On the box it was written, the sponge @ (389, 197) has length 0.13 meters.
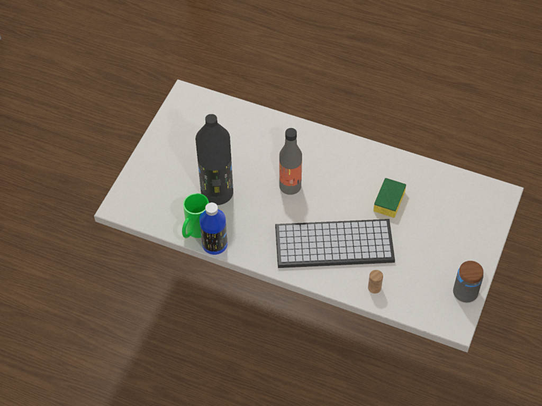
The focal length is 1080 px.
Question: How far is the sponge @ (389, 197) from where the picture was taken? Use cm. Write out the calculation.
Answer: Real span ≈ 13.0 cm (as stated)
Edges: (383, 214), (396, 180)
Apparent span = √((396 - 383)² + (214 - 180)²) = 36 px
Distance from the camera = focal length · real span / apparent span = 1080 · 13.0 / 36 = 390.0 cm
